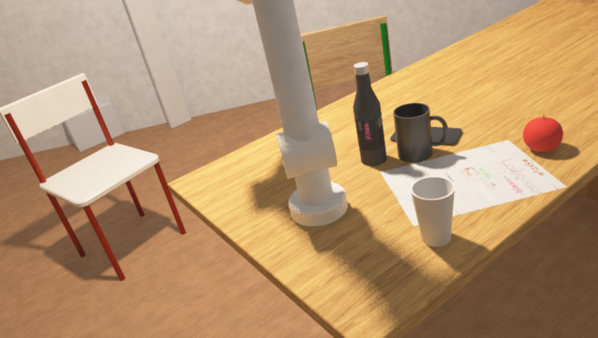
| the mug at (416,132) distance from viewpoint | 41in. |
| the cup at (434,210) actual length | 5in. |
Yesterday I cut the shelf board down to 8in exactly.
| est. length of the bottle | 9in. |
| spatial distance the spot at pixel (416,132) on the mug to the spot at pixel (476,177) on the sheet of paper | 6in. |
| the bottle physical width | 2in. |
